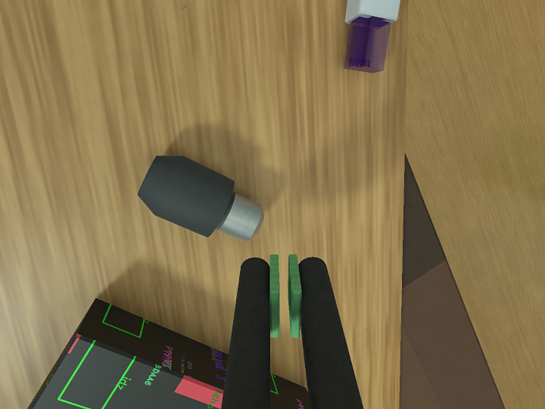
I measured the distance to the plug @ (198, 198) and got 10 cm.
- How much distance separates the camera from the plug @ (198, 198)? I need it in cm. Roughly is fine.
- 10 cm
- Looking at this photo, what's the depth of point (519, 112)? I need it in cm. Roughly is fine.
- 106 cm
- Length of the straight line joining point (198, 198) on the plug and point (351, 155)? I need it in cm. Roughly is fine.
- 6 cm
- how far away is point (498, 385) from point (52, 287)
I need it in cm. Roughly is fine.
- 167 cm
